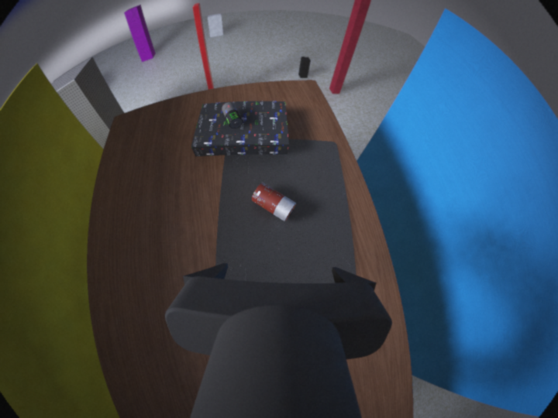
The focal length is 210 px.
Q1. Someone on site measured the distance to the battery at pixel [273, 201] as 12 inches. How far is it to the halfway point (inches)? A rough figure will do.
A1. 6 inches

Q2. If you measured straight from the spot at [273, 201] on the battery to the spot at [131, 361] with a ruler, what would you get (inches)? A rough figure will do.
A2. 15 inches

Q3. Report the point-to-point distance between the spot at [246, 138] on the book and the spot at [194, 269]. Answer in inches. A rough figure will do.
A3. 9 inches

